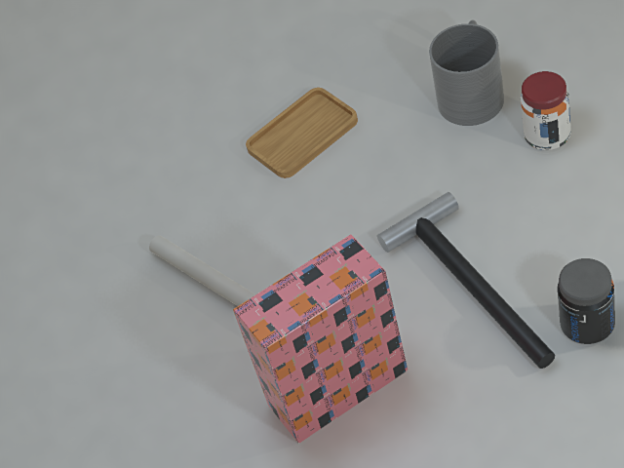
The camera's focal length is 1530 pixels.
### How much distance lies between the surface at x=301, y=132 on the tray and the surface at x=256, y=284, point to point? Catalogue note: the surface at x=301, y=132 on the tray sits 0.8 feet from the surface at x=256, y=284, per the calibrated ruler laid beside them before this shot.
0.8 feet

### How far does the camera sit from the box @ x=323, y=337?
5.3 feet

